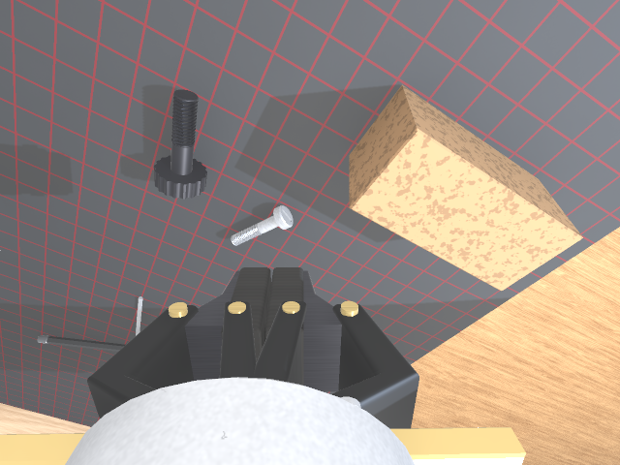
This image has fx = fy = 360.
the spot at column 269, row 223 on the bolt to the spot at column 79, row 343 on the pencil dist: 27.1 cm
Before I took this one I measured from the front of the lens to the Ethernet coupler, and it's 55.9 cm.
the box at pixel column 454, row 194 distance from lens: 15.5 cm
